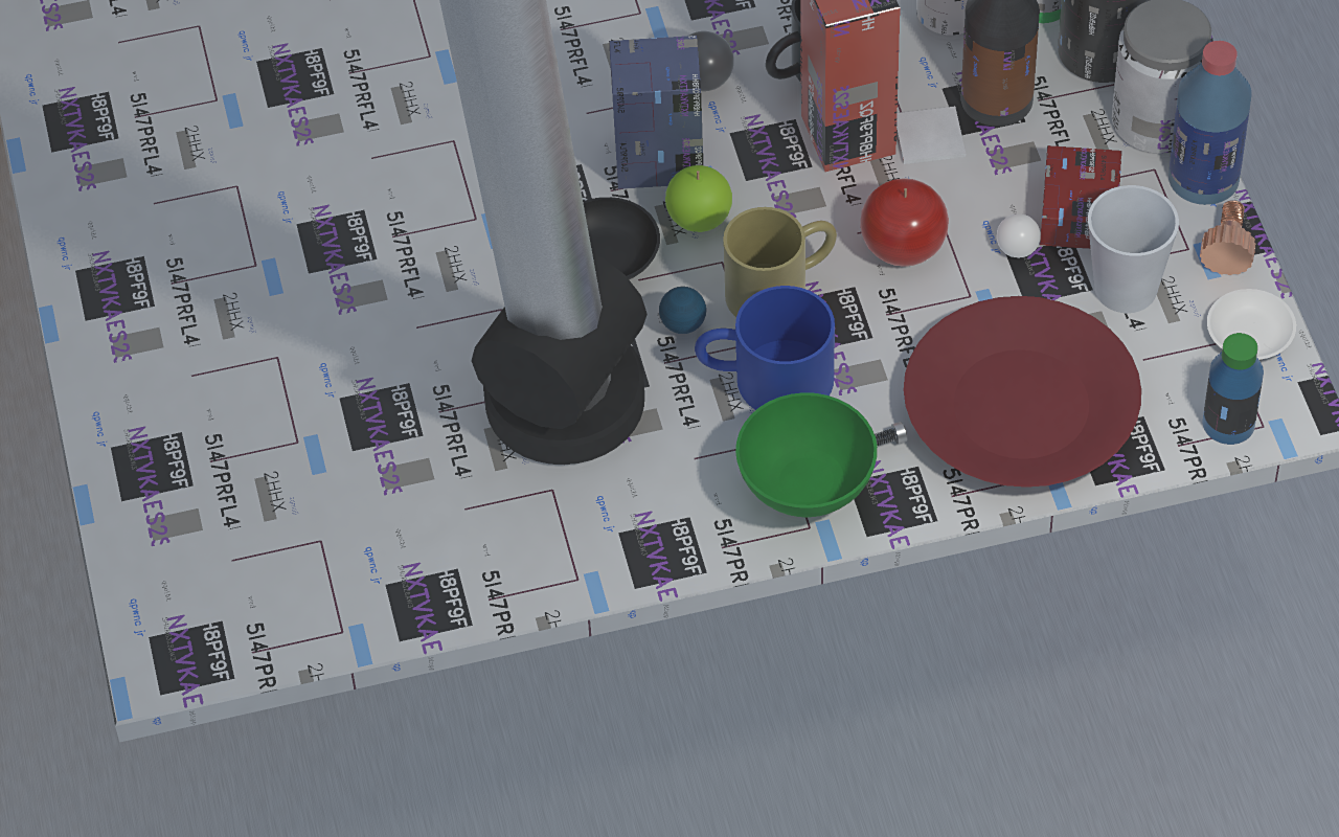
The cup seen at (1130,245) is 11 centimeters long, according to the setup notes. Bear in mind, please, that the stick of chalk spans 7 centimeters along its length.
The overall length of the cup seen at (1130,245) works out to 11 centimeters.
